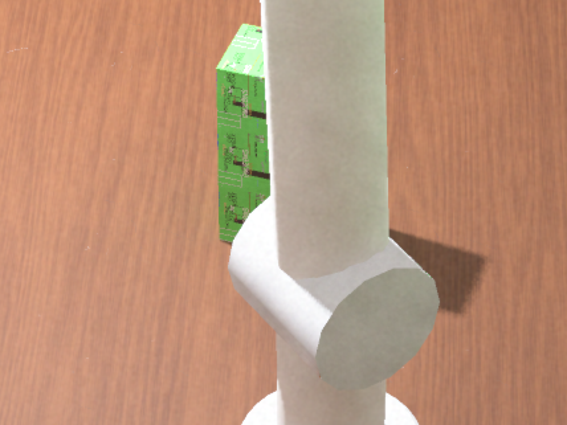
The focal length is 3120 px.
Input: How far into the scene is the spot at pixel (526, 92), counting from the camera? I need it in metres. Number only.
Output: 2.63
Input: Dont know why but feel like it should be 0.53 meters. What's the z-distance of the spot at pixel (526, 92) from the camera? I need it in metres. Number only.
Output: 2.63
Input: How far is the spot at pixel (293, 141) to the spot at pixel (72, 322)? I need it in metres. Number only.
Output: 0.43
